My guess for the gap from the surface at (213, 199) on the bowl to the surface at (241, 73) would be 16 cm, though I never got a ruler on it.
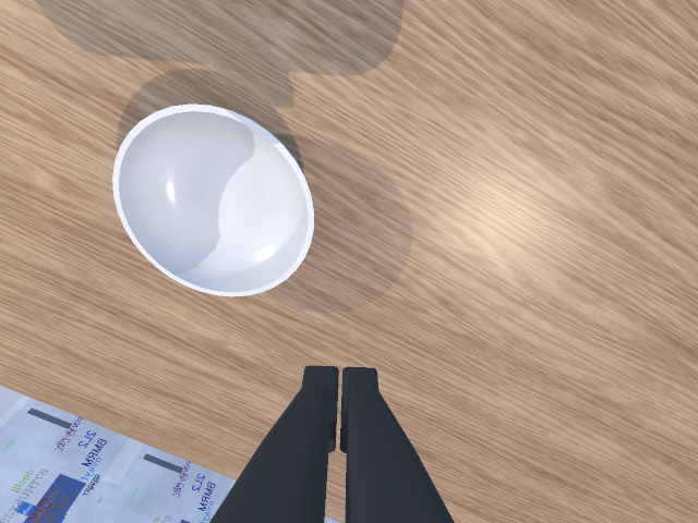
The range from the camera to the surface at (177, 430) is 32.6 cm.
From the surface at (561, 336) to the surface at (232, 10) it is 25.1 cm.
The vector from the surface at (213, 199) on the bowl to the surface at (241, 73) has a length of 6.7 cm.
